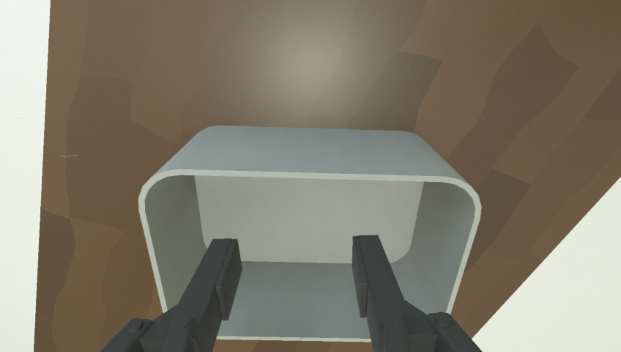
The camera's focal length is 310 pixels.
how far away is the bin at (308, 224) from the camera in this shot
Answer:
23.8 centimeters.
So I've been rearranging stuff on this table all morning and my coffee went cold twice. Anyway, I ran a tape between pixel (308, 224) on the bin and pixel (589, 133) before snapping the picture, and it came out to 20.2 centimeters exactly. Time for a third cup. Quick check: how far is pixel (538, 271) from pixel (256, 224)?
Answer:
23.8 centimeters.
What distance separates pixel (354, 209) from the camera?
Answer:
23.2 centimeters.
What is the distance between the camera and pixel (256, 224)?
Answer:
23.8 centimeters.
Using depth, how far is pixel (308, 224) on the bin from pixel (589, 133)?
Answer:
20.2 centimeters.
